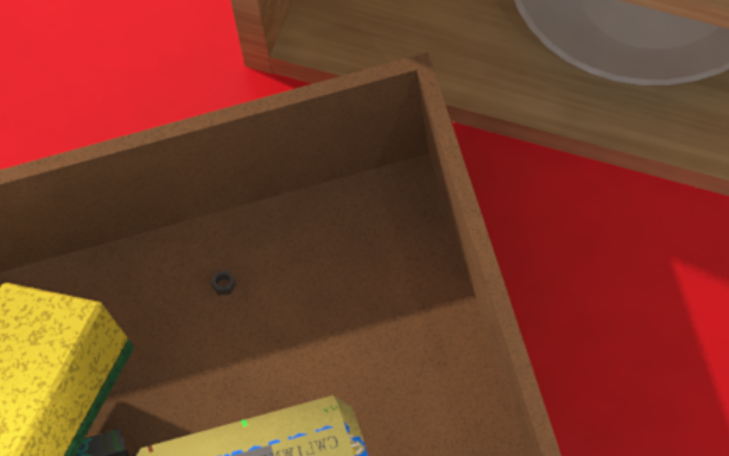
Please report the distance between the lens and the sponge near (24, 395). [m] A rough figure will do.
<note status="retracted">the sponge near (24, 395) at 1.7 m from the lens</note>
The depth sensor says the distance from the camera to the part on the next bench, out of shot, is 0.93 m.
2 m
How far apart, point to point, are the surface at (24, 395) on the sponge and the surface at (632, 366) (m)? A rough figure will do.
0.3 m
